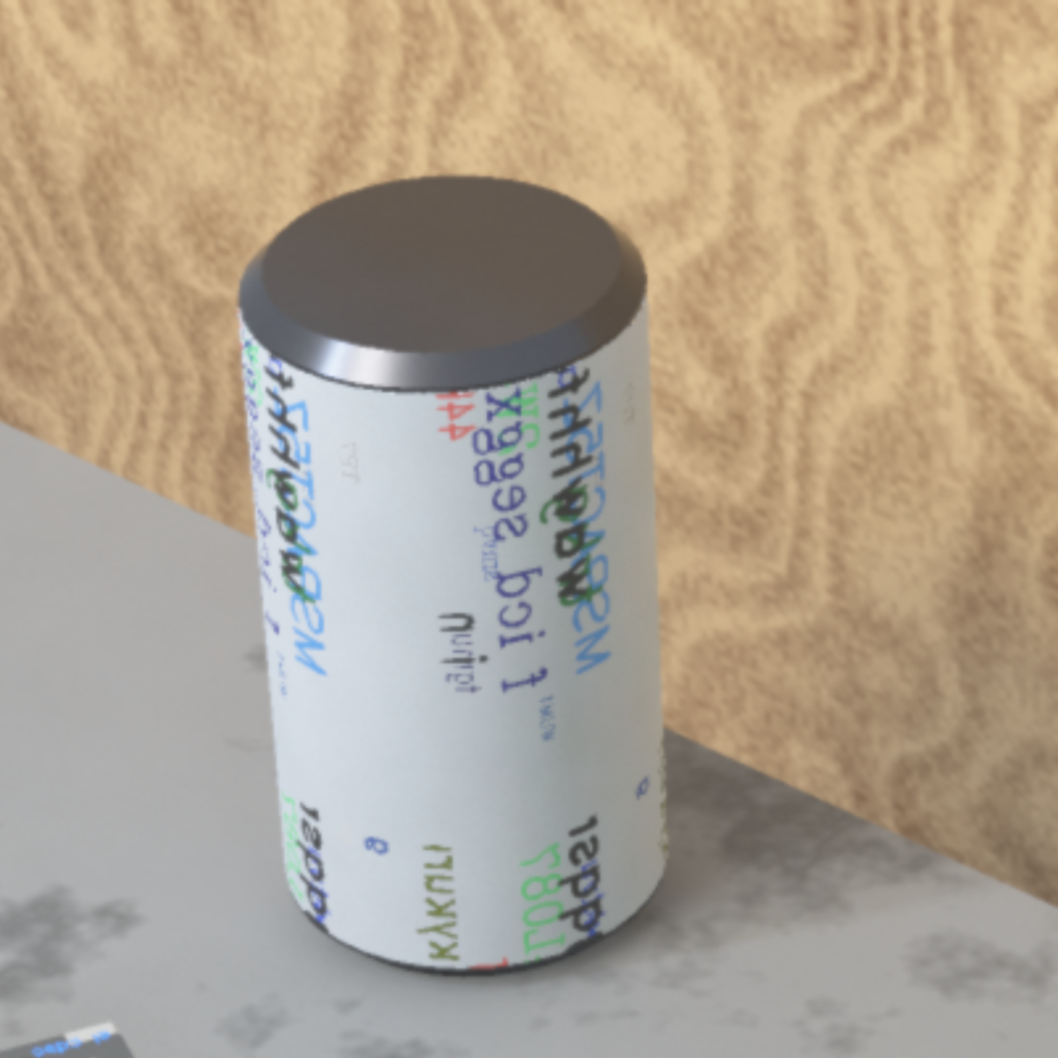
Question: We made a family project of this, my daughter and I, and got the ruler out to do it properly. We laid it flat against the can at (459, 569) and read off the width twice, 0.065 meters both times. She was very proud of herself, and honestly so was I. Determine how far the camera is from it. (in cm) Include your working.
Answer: Physical size ≈ 6.5 cm, as given
Edge pixels: (262, 585), (656, 566)
Apparent size = √((656 − 262)² + (585 − 566)²) = 394 px
Focal length ≈ 5470 px
Distance = focal length × physical size / apparent size = 5470 × 6.5 / 394 = 90.2 cm
